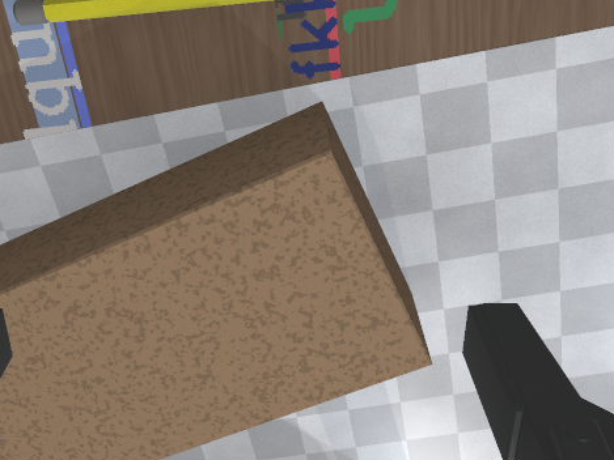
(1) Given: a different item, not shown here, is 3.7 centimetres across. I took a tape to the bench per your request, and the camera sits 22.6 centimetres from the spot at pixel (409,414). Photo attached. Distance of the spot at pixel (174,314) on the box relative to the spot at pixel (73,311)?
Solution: around 2.4 centimetres
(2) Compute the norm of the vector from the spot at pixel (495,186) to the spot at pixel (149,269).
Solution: around 9.3 centimetres
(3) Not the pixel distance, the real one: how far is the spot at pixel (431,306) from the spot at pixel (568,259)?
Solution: around 4 centimetres
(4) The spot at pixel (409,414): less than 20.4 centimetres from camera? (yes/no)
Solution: no
